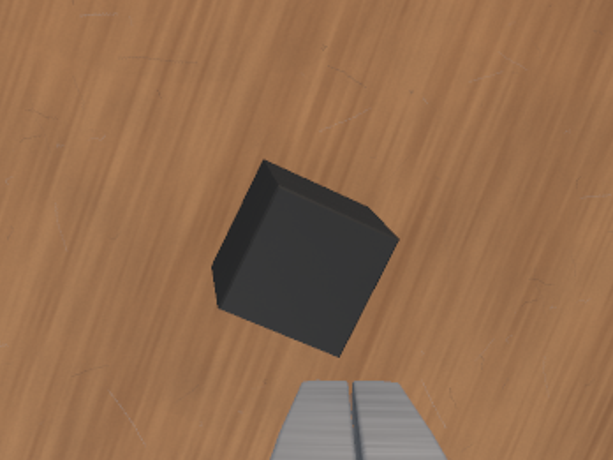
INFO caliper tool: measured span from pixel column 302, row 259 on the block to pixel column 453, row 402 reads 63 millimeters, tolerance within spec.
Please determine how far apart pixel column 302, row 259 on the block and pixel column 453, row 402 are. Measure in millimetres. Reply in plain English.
63 millimeters, as you mentioned.
